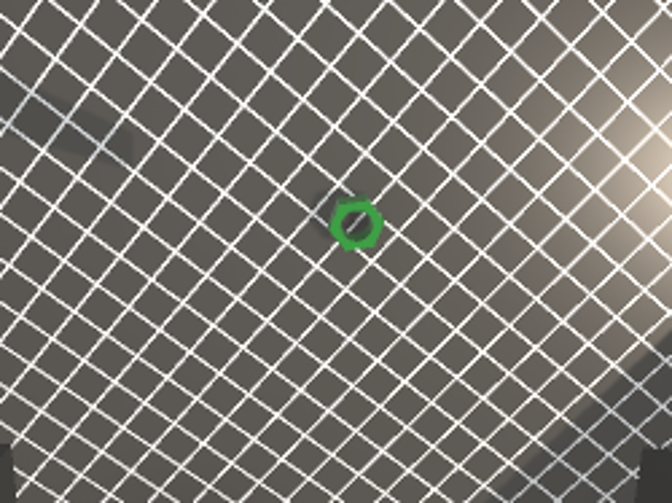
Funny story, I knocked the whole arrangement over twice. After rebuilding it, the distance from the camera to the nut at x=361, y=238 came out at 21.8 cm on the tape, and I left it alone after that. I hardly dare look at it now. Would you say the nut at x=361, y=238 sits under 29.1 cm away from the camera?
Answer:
yes
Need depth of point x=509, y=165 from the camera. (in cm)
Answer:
approx. 21.9 cm
